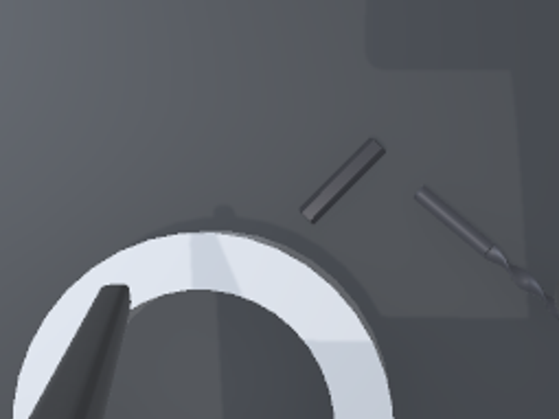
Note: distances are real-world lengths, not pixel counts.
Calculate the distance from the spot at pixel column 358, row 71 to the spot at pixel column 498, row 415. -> Close to 11.3 cm.
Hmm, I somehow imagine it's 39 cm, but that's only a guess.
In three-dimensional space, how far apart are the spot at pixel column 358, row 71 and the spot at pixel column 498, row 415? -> That's roughly 11.3 cm.
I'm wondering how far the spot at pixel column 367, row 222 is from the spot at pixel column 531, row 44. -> Around 7.6 cm.
